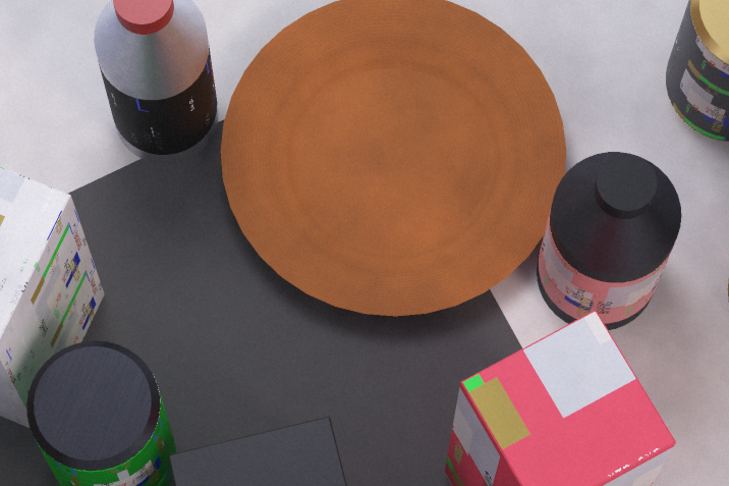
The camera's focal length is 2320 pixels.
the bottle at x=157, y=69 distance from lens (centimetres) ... 119.7
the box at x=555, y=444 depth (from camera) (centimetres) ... 106.6
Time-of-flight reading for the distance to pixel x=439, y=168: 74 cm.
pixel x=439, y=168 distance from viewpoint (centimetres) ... 74
